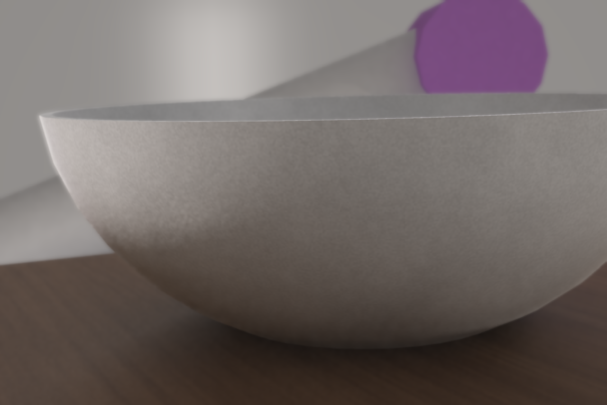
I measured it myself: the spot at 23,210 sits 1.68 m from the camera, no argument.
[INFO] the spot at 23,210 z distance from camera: 1.68 m
